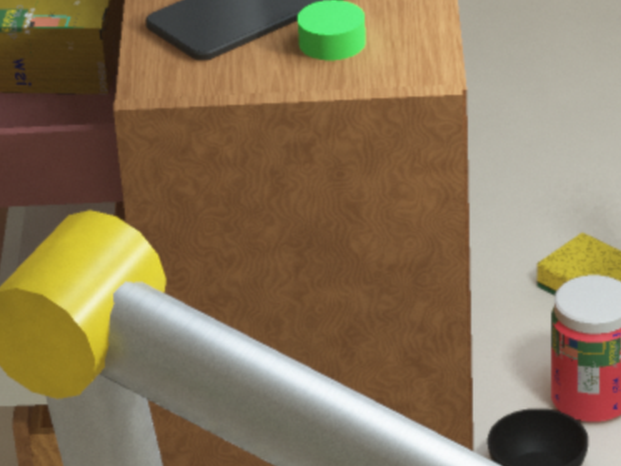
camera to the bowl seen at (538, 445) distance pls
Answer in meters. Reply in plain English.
2.34 m, roughly.
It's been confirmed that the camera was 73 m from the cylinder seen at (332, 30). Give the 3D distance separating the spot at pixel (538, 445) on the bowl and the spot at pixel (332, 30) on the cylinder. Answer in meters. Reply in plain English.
Roughly 0.54 m.
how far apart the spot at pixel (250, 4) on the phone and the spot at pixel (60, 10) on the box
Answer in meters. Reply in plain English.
0.17 m or so.
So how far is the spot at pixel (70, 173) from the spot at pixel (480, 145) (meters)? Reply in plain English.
0.84 m
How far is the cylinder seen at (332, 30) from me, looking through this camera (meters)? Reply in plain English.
It looks closer to 1.96 m, so I'd double-check that 73 m.
